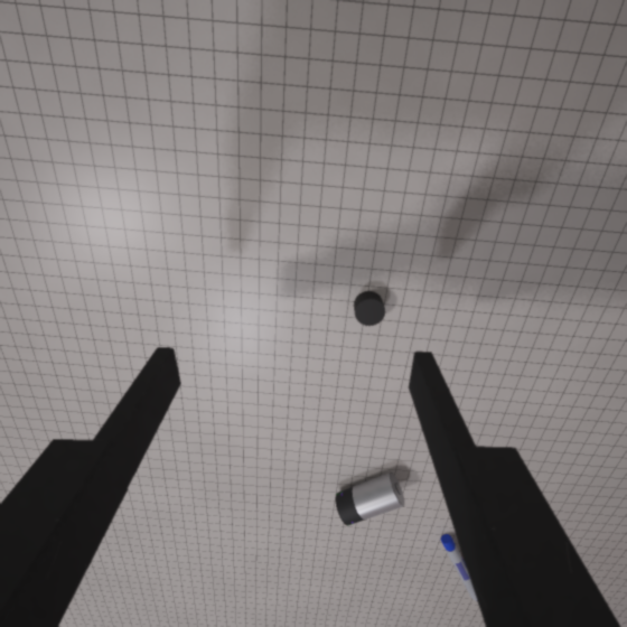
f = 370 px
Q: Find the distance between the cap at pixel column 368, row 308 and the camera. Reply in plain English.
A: Relative to the camera, the cap at pixel column 368, row 308 sits at a depth of 22.1 cm.
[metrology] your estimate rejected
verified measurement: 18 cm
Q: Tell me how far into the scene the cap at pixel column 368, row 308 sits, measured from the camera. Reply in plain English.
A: The depth of the cap at pixel column 368, row 308 is 18 cm.
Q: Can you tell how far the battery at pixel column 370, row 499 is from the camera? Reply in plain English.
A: The distance from the camera to the battery at pixel column 370, row 499 is 23.3 cm.
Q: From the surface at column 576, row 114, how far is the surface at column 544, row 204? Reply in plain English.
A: The Euclidean distance from the surface at column 576, row 114 to the surface at column 544, row 204 measures 3.5 cm.
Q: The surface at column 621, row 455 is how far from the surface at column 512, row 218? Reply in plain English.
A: The Euclidean distance from the surface at column 512, row 218 to the surface at column 621, row 455 measures 18 cm.
